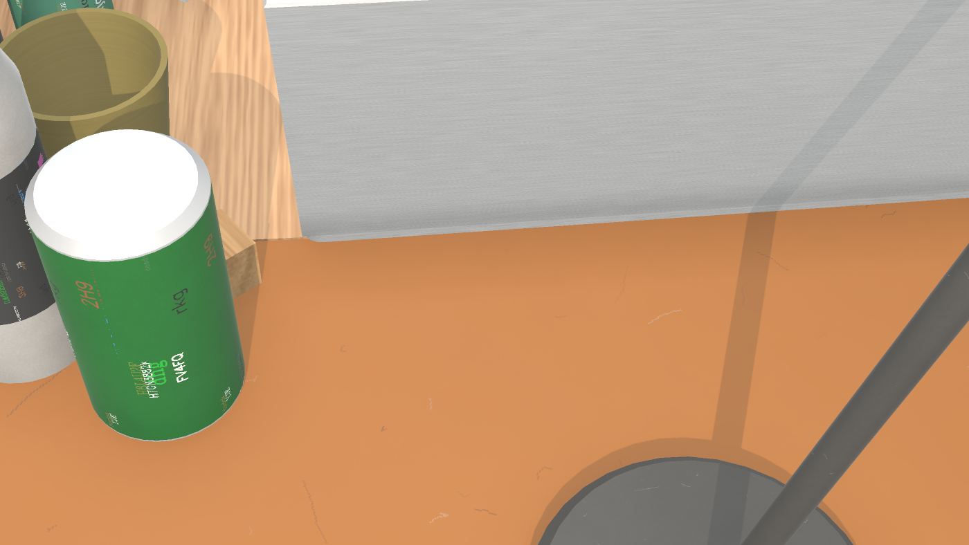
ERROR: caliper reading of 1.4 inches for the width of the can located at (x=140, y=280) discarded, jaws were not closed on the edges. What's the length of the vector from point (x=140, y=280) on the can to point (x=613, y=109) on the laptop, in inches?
7.5 inches

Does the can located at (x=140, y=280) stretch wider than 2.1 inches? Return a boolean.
True

